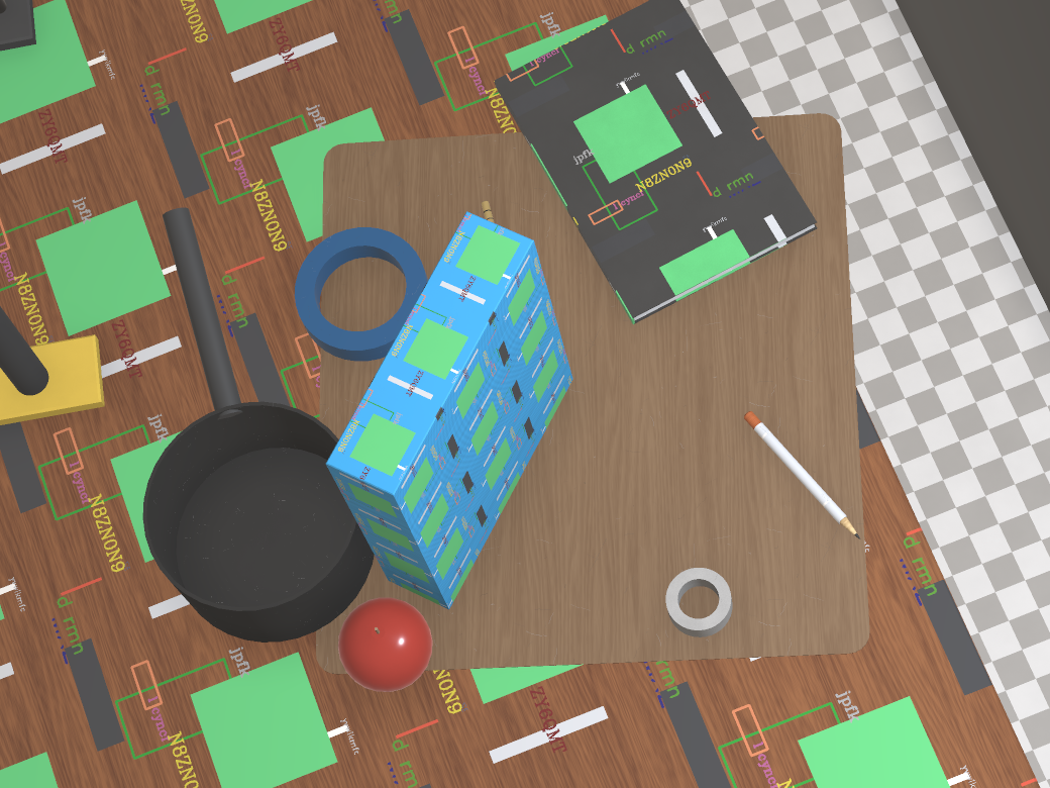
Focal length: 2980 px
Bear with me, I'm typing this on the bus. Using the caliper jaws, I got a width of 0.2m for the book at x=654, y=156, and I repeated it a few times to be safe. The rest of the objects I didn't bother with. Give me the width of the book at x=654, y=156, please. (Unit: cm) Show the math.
Actual size ~ 20.0 cm, as given
No estimate is needed, so the answer is 20.0 cm.
